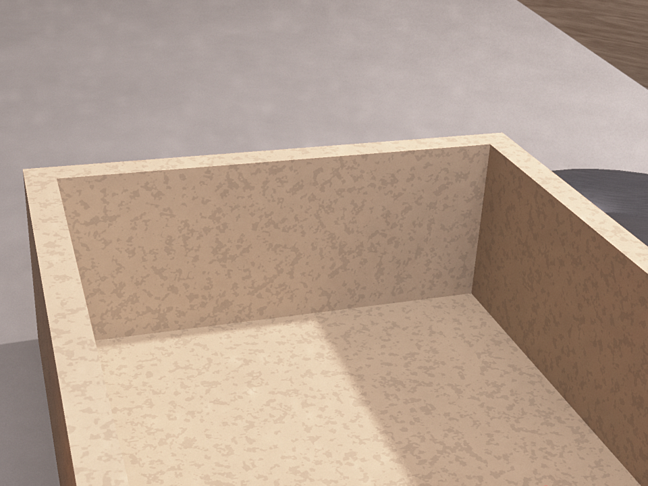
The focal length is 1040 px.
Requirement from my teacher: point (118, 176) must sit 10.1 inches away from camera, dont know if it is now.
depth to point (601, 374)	14.7 inches
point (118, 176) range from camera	15.5 inches
